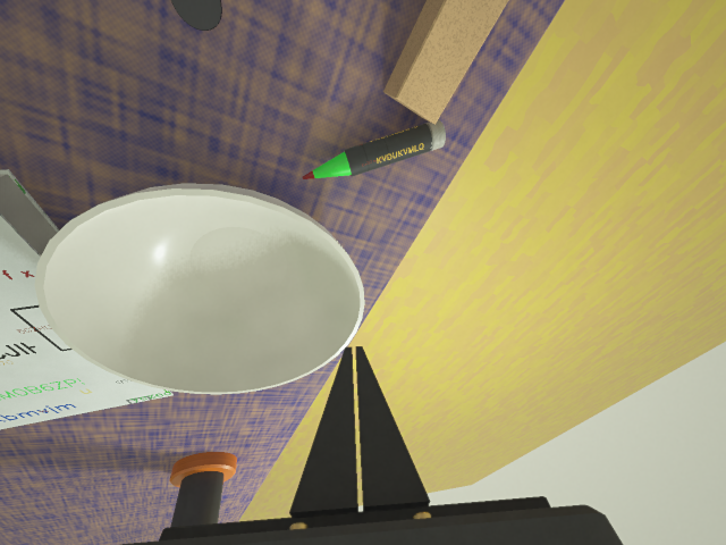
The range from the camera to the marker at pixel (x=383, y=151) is 167 millimetres.
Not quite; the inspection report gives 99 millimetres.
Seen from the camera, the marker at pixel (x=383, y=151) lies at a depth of 99 millimetres.
